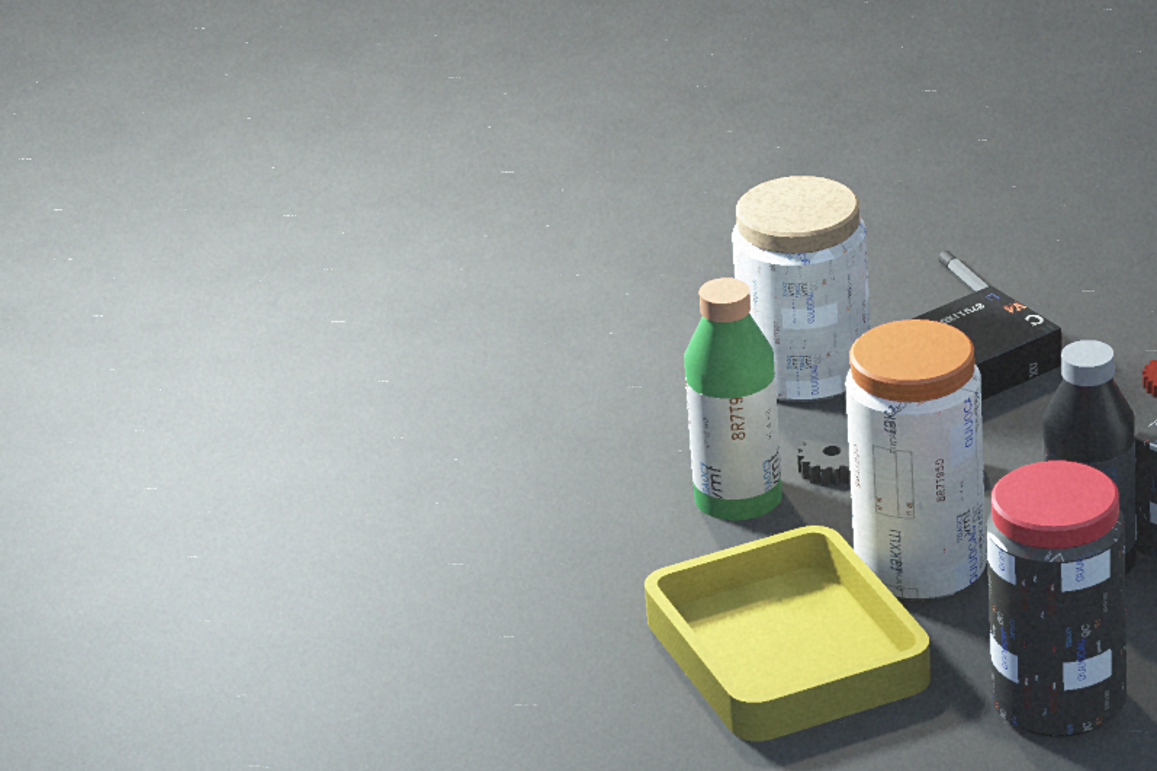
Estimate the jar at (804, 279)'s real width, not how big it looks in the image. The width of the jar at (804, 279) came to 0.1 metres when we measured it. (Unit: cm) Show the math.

True size ≈ 10.0 cm, as given
Answer: 10.0 cm
